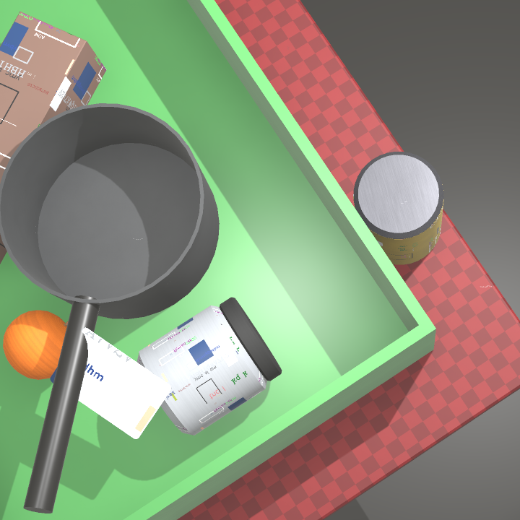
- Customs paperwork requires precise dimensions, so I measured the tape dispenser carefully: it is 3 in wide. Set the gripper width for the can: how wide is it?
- approx. 2.8 in
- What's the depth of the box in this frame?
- approx. 40.2 in
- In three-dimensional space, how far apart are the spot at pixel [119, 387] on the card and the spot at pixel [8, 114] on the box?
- approx. 10.3 in
